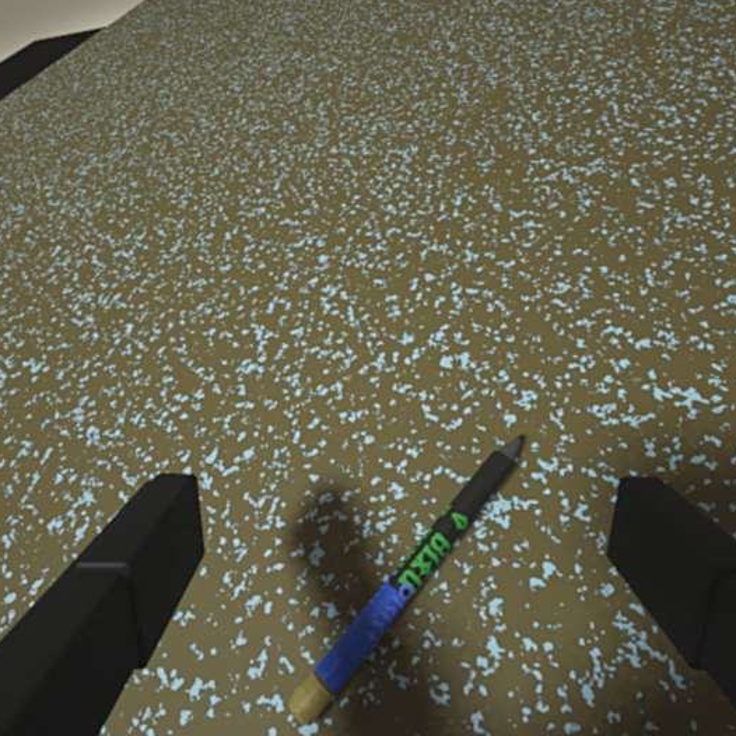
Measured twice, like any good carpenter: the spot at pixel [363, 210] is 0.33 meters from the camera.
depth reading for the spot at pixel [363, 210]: 0.33 meters.
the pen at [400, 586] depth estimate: 0.163 meters.
